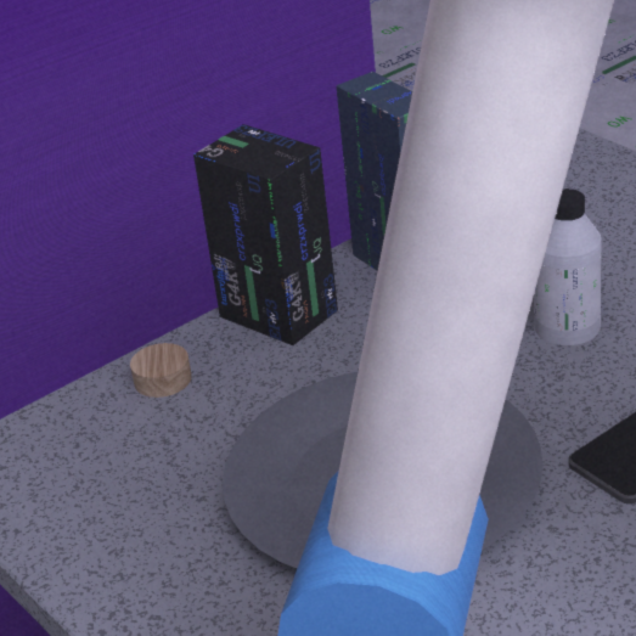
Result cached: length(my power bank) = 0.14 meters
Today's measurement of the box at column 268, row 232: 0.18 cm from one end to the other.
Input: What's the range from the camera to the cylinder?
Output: 1.21 meters, roughly.
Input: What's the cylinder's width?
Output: I'd say 0.05 meters.
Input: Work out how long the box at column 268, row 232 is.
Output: It looks closer to 0.18 meters, so I'd double-check that 0.18 cm.
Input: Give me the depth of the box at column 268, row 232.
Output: Maybe 1.21 meters.
